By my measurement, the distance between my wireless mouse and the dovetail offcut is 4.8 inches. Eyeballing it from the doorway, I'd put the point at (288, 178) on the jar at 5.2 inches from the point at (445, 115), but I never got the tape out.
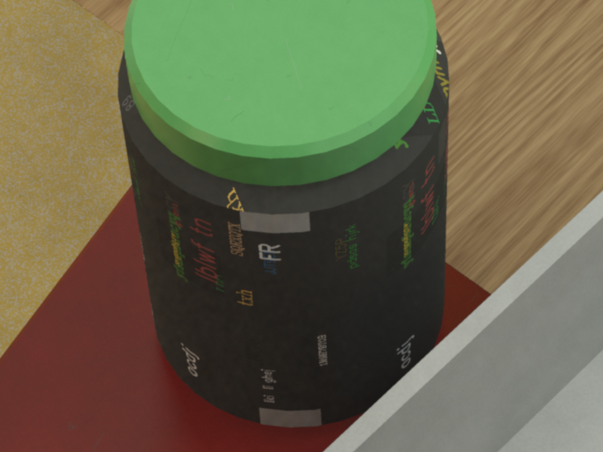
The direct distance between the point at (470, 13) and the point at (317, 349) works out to 6.2 inches.
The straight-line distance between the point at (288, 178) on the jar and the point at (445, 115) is 1.9 inches.
